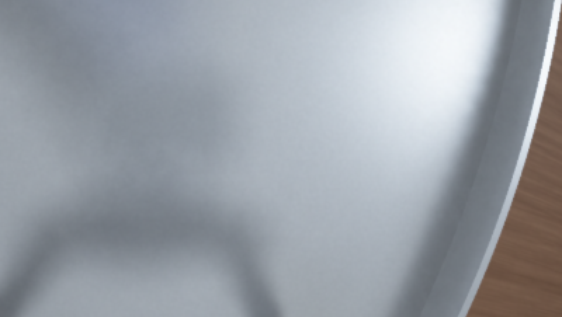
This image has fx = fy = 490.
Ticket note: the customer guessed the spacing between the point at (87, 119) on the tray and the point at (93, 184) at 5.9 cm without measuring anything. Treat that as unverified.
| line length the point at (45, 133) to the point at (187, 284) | 4.7 cm |
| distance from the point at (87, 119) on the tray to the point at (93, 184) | 1.4 cm |
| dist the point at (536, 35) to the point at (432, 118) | 3.7 cm |
